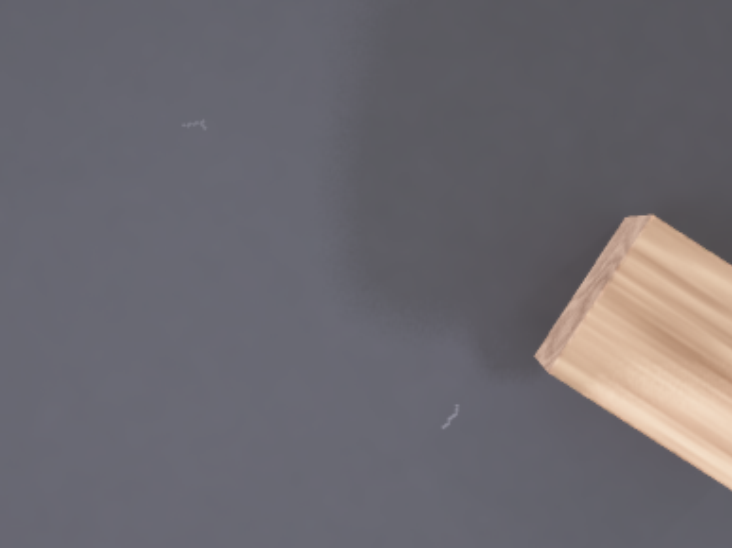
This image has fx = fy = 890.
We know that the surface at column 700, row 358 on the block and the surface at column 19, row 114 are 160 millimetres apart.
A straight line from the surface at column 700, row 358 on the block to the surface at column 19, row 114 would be 160 millimetres long.
